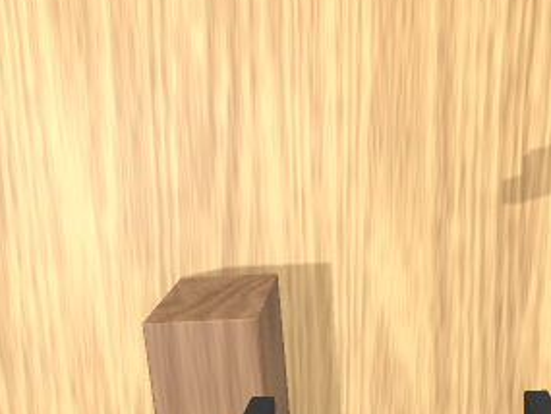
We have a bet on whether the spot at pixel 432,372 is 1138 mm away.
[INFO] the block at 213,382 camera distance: 307 mm.
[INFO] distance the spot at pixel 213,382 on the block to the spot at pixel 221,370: 7 mm.
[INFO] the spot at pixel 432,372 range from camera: 352 mm.
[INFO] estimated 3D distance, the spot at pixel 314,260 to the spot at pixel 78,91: 141 mm.
